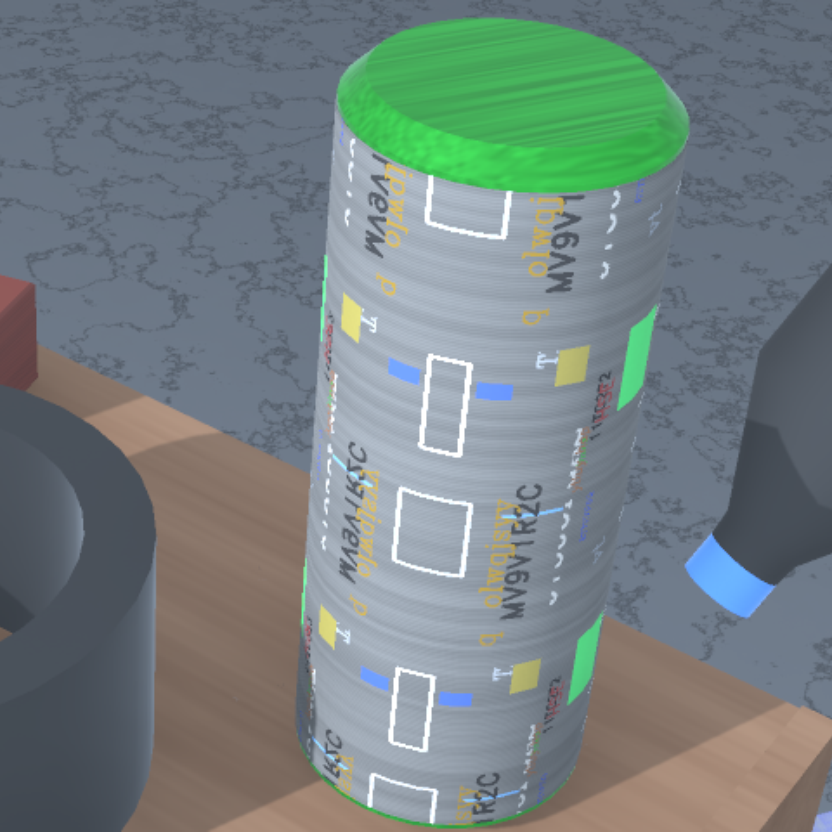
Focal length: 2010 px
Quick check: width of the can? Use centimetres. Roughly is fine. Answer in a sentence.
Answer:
It measures about 5 centimeters.
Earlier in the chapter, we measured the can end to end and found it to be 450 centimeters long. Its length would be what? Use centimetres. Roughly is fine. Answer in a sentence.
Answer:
About 14 centimeters, going by the photo. Is 450 centimeters a typo?
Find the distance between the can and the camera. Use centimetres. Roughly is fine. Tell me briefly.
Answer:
30 centimeters from the camera.
